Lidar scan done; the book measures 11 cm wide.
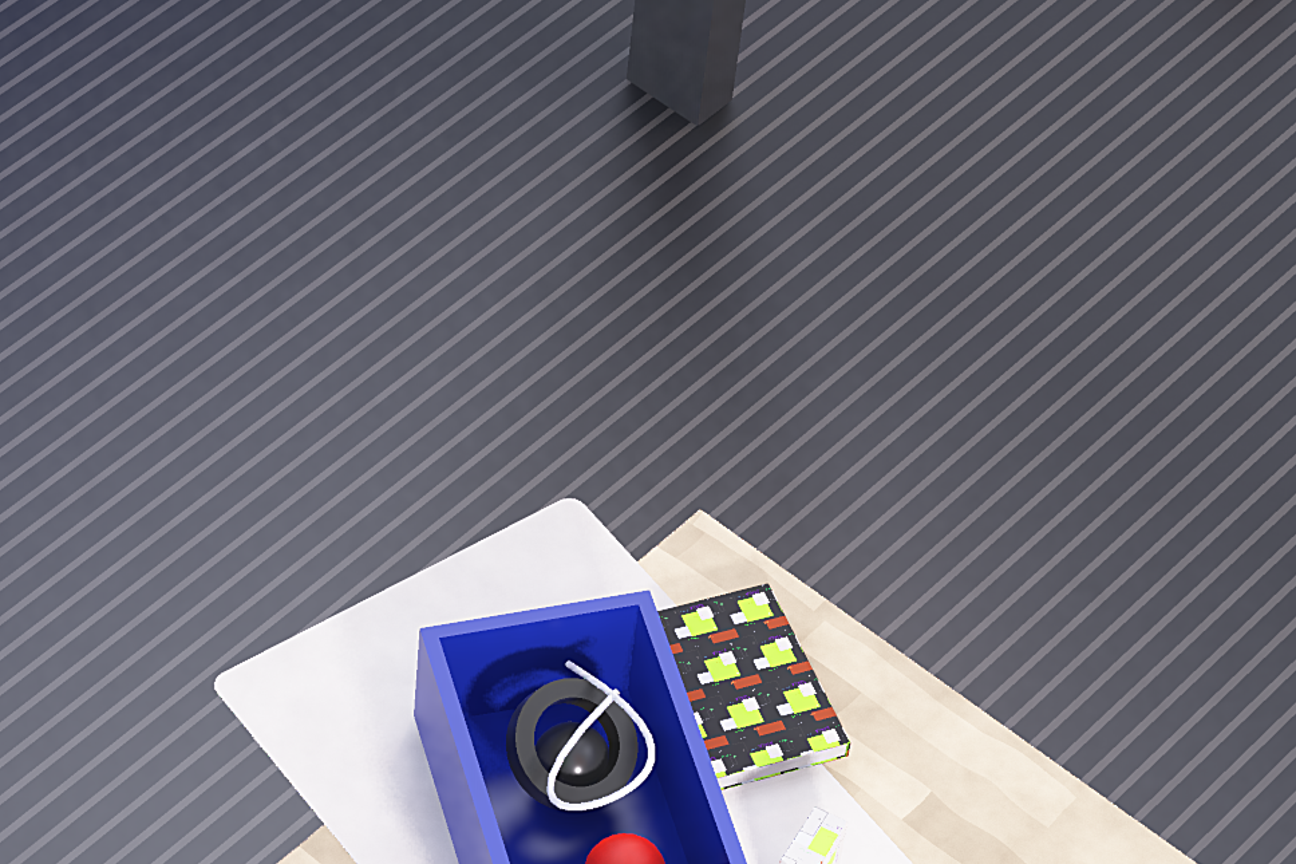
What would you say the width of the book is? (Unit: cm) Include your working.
Real span = 11.0 cm (from the question)
So the width is 11.0 cm.
